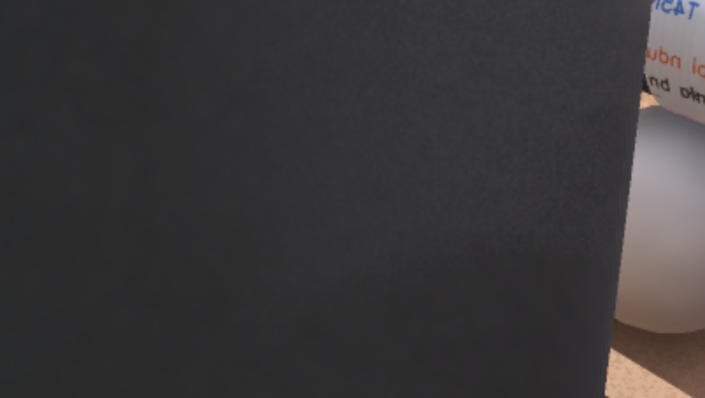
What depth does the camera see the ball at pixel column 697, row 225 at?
The distance from the camera to the ball at pixel column 697, row 225 is 0.422 metres.
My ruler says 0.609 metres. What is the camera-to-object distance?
The camera sees the ball at pixel column 697, row 225 at a depth of 0.609 metres.
